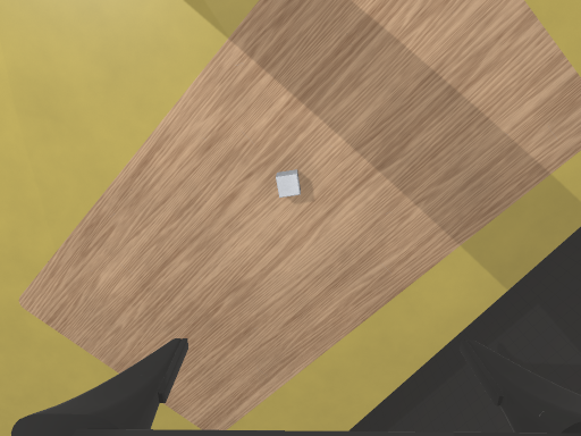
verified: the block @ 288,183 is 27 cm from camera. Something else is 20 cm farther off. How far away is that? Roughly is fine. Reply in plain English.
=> That would be 47 cm.
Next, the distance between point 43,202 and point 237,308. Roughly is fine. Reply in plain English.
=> Straight line: 18 cm.
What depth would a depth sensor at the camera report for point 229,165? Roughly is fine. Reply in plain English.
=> 28 cm.
